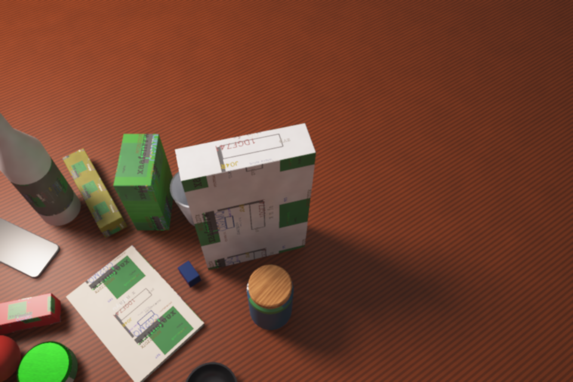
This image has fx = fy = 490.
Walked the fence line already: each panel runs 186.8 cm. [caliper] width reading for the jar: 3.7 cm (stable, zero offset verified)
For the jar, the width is 3.7 cm.
